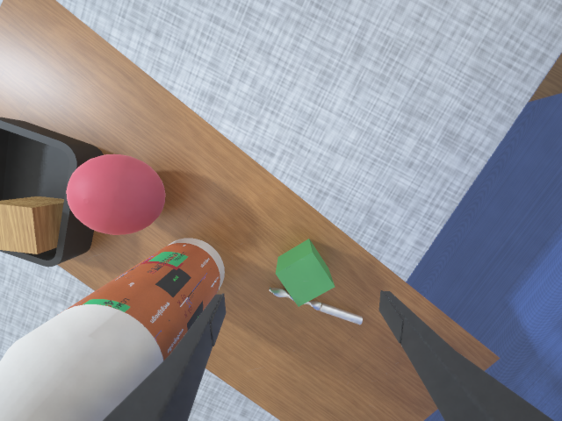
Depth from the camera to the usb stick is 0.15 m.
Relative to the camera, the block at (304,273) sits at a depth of 0.194 m.
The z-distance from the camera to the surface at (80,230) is 0.219 m.
